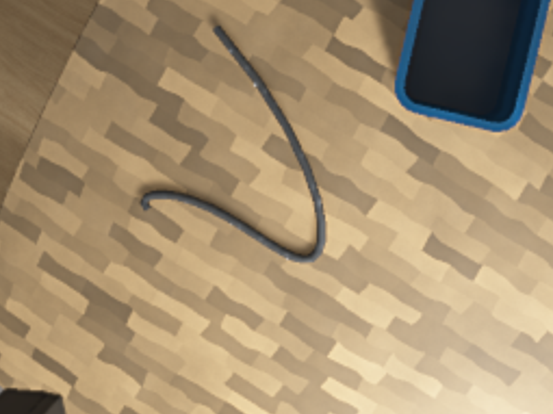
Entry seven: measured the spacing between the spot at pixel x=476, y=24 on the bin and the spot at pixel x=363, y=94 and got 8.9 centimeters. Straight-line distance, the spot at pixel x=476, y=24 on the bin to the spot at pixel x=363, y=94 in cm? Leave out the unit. 8.9
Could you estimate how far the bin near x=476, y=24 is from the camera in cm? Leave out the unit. 44.1
